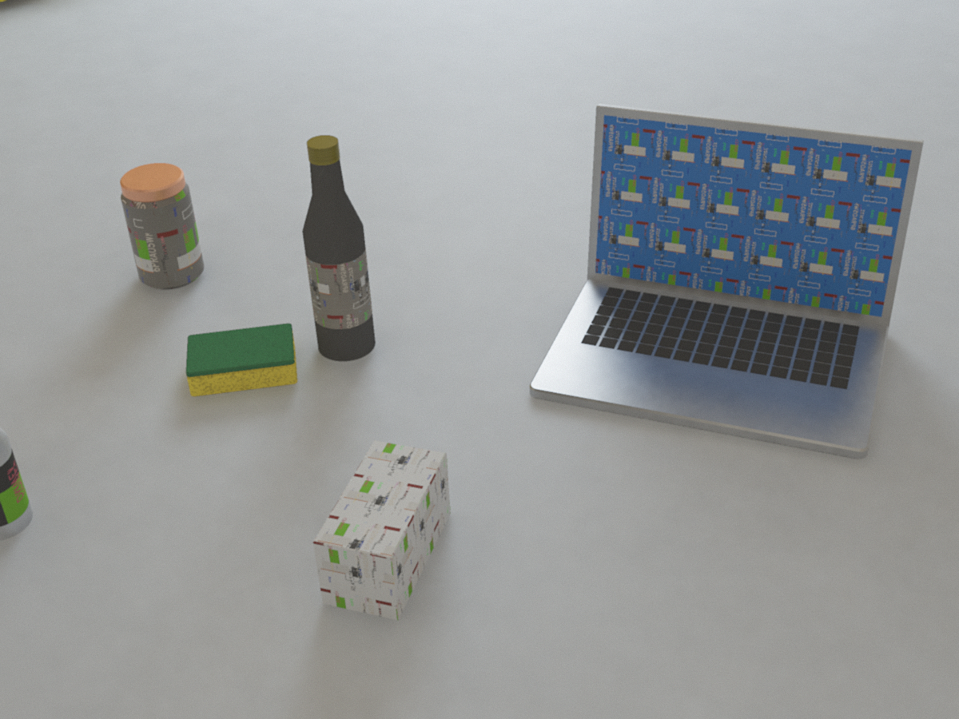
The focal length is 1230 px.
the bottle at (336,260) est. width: 0.058 meters
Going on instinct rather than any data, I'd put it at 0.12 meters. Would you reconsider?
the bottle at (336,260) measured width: 0.058 meters
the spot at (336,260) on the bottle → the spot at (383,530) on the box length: 0.335 meters
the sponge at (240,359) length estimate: 0.107 meters
